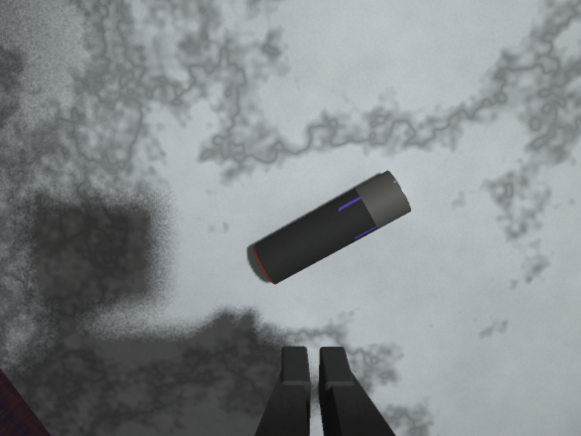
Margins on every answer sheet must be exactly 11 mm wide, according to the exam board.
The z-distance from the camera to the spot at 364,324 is 214 mm.
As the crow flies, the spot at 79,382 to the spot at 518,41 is 271 mm.
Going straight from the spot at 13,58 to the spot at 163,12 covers 72 mm.
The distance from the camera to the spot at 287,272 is 190 mm.
